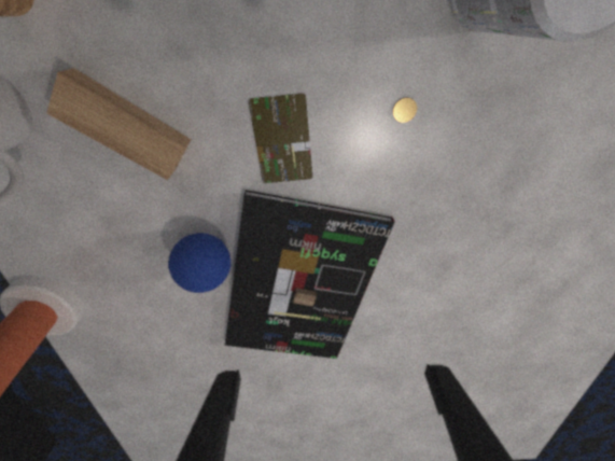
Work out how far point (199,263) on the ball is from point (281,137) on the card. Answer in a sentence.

They're about 6 inches apart.

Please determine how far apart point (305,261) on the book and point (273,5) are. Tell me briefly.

10 inches or so.

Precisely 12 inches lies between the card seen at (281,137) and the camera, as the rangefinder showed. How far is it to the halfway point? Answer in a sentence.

Going by the figure you gave, it's 6 inches.

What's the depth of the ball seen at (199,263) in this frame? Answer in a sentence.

The depth is 12.3 inches.

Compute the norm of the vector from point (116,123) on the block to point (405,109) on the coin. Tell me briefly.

Straight line: 9.4 inches.

